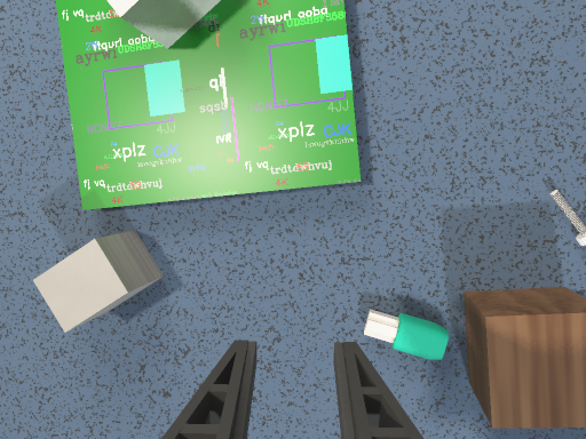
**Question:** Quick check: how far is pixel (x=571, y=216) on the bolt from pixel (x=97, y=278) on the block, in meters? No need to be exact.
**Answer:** My estimate is 0.22 meters.

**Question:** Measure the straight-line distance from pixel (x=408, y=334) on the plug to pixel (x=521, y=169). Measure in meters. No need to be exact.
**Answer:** About 0.1 meters.

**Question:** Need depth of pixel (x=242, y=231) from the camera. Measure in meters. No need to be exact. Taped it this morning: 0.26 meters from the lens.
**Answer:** That's given as 0.26 meters.

